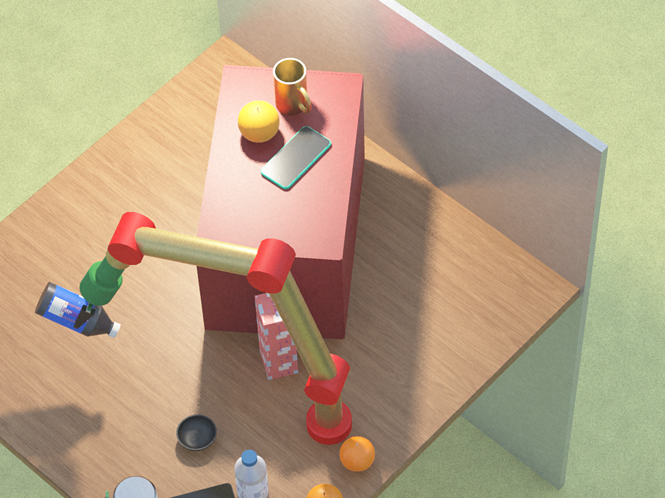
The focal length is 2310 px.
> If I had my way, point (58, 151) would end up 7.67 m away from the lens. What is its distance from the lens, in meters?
about 6.08 m
